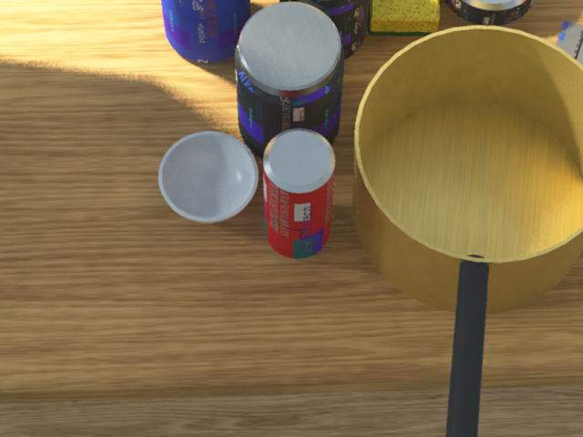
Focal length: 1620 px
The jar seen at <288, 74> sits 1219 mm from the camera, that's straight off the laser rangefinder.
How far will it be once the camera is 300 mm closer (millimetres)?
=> 919 mm
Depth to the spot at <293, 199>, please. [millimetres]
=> 1191 mm
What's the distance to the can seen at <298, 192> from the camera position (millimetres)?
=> 1179 mm
